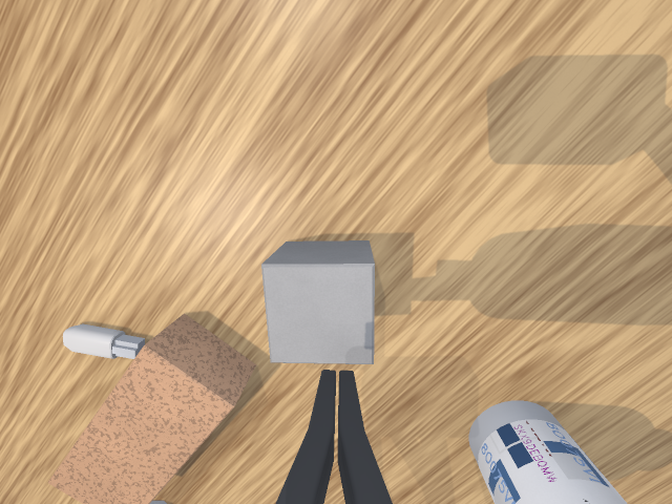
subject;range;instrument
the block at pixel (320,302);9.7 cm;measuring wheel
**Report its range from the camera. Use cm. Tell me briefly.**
The distance between the lens and the block at pixel (320,302) is 9.7 centimeters.

